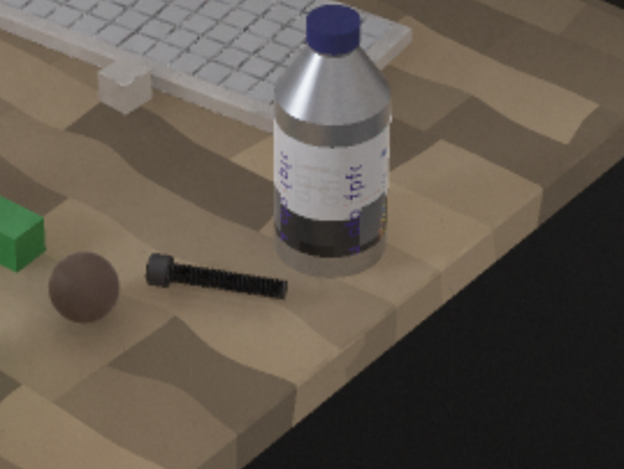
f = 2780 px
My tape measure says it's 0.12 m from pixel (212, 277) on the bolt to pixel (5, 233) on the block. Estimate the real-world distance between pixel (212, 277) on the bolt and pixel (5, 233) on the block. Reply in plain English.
0.12 m
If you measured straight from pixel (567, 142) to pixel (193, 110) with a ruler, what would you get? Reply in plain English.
Straight line: 0.23 m.
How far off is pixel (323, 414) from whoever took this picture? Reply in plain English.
That's 2.21 m.
